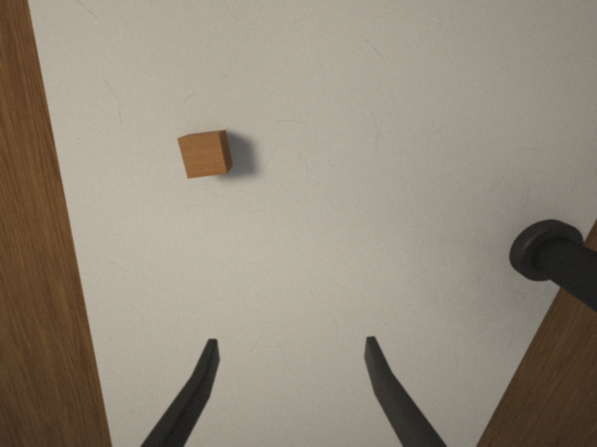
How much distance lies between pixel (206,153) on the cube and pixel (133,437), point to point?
55 cm.

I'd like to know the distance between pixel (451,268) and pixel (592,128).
23.8 cm.

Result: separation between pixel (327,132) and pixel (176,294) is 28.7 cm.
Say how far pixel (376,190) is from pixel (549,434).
223.3 cm.

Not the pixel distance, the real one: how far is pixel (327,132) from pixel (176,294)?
28.7 cm.

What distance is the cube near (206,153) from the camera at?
29.2 cm.

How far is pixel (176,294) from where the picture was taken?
39.9 cm.

